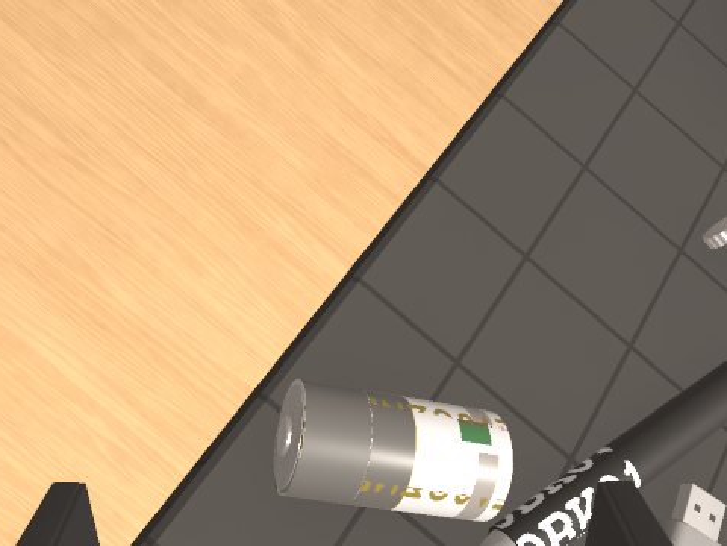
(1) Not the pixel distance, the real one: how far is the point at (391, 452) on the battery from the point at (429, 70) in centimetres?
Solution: 106 centimetres
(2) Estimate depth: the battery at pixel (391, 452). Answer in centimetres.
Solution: 15 centimetres
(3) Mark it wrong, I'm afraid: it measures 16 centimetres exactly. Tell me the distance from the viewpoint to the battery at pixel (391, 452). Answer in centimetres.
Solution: 16 centimetres
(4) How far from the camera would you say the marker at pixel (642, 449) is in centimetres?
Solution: 20.1 centimetres
